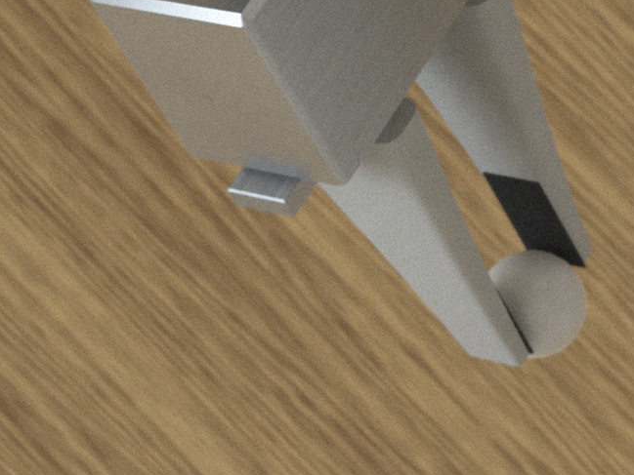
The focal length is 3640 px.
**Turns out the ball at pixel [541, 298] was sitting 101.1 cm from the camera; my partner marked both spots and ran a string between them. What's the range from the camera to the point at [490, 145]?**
roughly 99.9 cm

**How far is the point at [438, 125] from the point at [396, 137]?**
roughly 47.8 cm

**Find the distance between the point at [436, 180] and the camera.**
roughly 94.7 cm

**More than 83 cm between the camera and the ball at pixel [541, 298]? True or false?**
true

